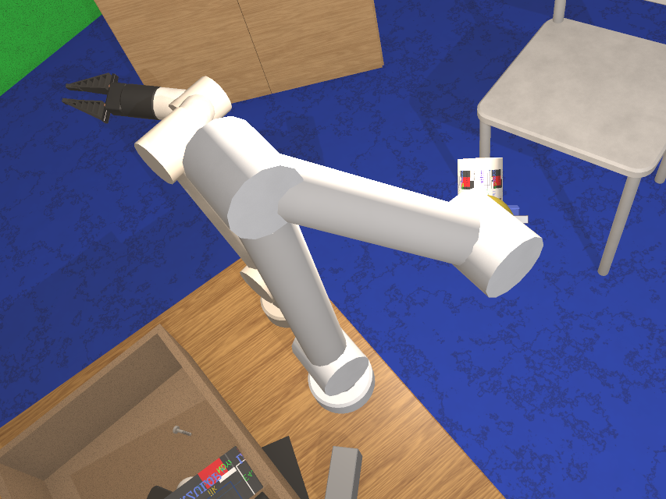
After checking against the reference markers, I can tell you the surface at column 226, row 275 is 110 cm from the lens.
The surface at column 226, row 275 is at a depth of 110 cm.
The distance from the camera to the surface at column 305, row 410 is 93 cm.
